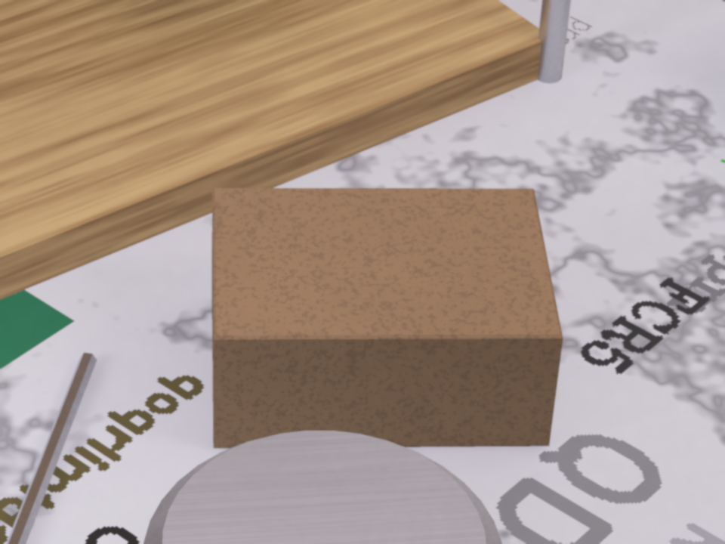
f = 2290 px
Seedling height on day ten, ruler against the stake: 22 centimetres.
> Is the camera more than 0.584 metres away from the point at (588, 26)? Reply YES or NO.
YES
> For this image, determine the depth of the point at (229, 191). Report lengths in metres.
About 0.67 metres from the camera.
